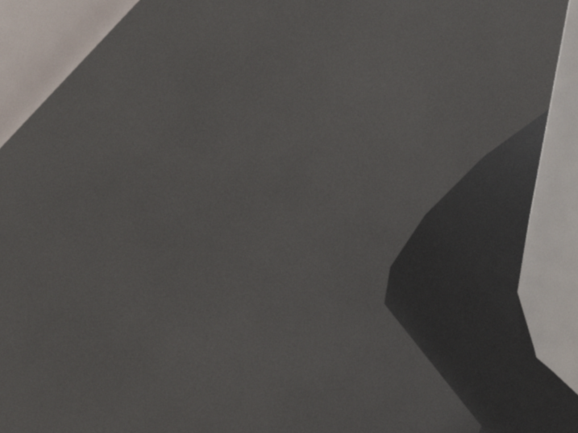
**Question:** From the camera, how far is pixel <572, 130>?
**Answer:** 58.4 cm

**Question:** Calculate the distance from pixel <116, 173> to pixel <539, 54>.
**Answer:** 14.5 cm

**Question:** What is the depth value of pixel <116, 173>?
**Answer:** 95 cm

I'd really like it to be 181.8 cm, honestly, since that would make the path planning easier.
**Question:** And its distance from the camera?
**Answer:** 95 cm

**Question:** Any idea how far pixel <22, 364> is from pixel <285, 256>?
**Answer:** 9.2 cm

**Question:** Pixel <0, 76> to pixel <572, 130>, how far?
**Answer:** 24.4 cm

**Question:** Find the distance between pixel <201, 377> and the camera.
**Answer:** 92 cm

